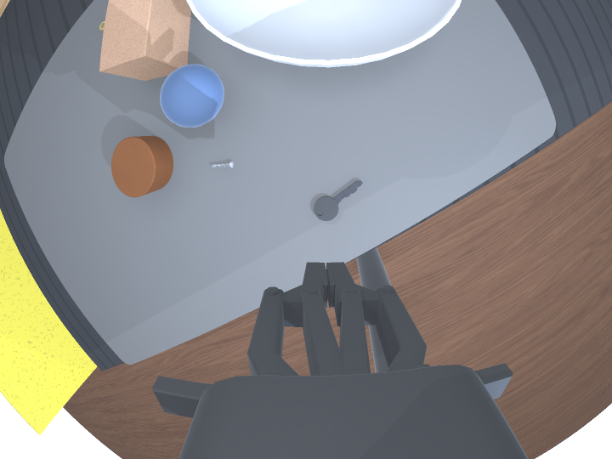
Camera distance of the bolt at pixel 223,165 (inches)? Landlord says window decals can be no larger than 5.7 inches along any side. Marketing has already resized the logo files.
8.6 inches
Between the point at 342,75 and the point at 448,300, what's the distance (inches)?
46.3 inches
